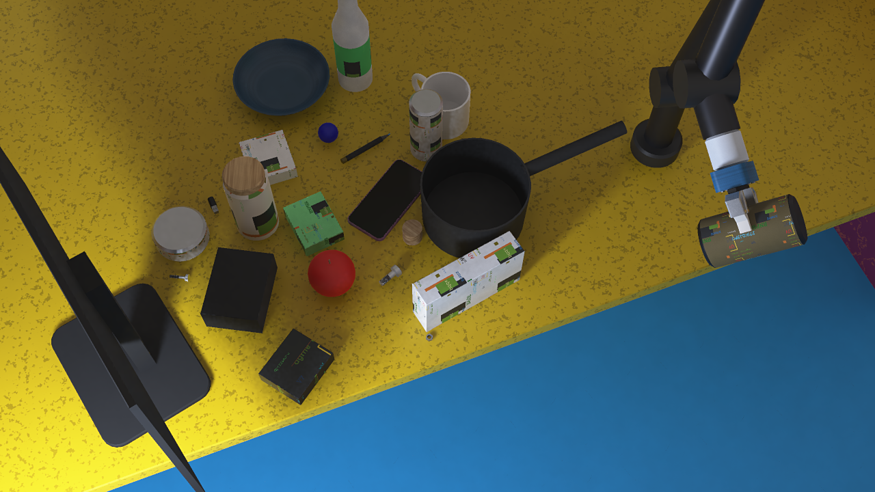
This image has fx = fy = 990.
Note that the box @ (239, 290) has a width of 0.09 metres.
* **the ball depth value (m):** 1.57
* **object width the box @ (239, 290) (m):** 0.09
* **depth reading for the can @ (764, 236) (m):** 1.18
